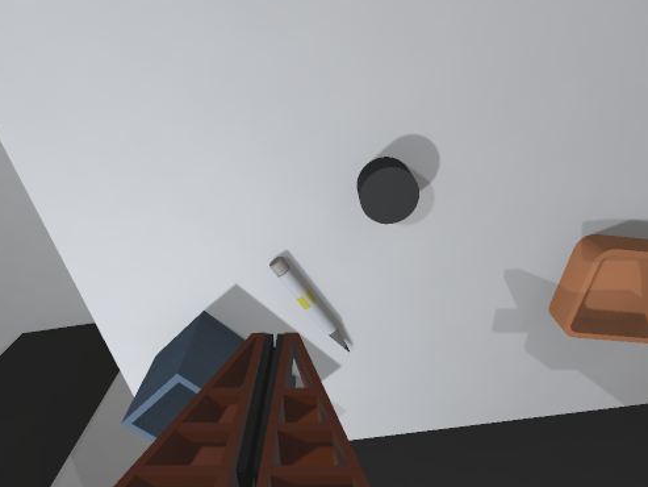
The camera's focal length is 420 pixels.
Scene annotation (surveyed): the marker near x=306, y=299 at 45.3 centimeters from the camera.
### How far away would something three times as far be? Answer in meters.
1.359

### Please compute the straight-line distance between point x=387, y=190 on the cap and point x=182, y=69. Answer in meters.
0.207

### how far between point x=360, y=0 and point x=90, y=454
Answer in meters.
2.704

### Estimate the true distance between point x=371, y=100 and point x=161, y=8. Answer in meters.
0.188

